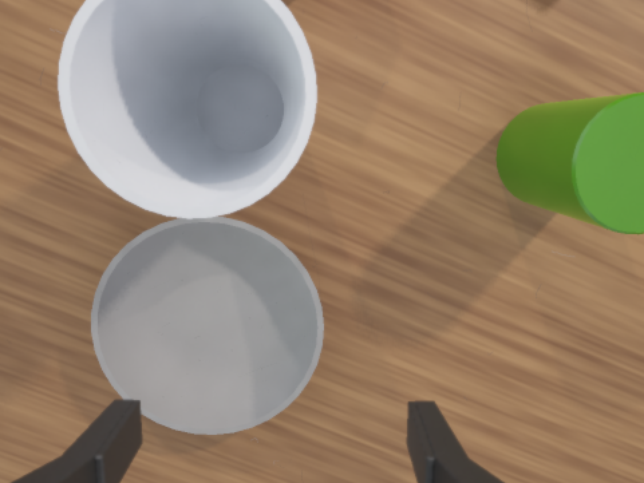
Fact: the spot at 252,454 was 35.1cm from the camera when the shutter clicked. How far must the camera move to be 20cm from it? 15.1cm
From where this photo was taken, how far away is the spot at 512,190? 30.8cm
